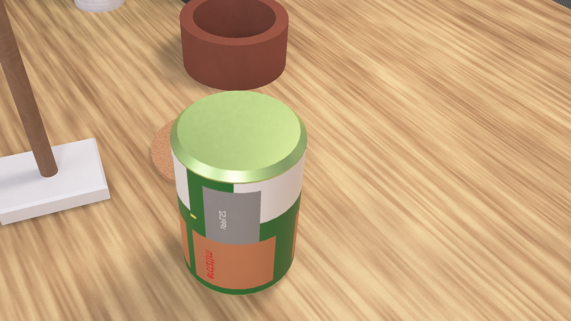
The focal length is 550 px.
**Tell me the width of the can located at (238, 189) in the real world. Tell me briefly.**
roughly 70 millimeters

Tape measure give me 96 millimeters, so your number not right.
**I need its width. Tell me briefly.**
96 millimeters wide.

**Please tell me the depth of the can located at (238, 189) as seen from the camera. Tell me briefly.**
The camera is 374 millimeters from the can located at (238, 189).

